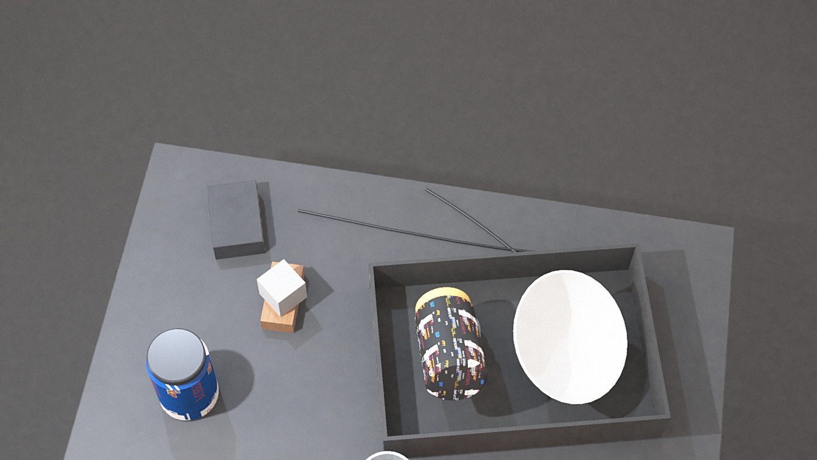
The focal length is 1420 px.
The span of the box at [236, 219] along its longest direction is 11 centimeters.
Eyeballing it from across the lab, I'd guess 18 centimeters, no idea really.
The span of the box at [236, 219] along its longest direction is 11 centimeters.
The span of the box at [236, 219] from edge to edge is 7 centimeters.
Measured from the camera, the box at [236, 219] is 205 centimeters away.
